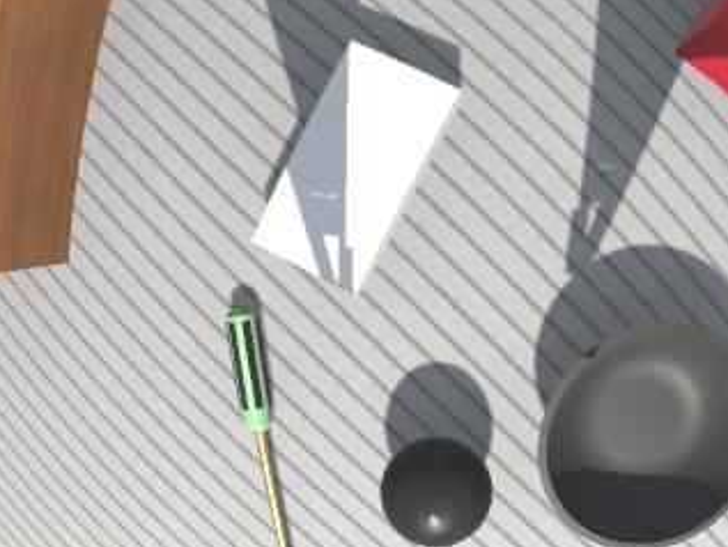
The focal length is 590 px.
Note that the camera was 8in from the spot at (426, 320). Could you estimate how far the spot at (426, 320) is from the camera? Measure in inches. 8in
